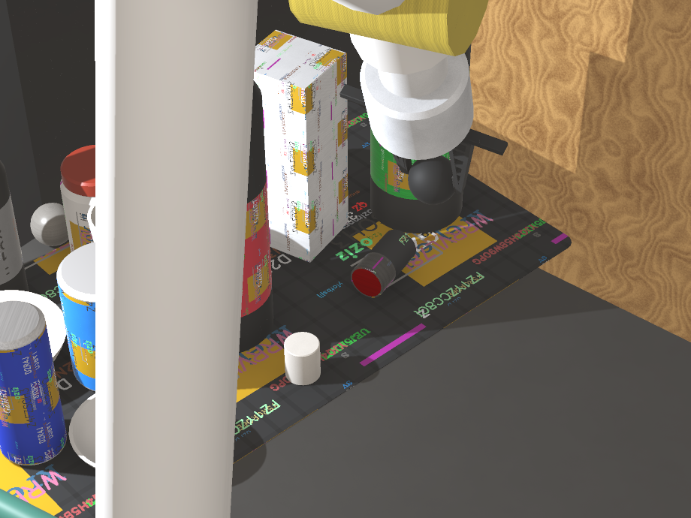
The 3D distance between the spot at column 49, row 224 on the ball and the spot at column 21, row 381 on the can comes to 273 mm.
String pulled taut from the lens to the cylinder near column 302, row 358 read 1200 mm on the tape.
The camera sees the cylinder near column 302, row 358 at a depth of 1200 mm.
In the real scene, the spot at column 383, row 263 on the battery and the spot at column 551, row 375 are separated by 176 mm, point to point.
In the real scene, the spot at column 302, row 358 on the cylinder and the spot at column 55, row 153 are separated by 1633 mm, point to point.
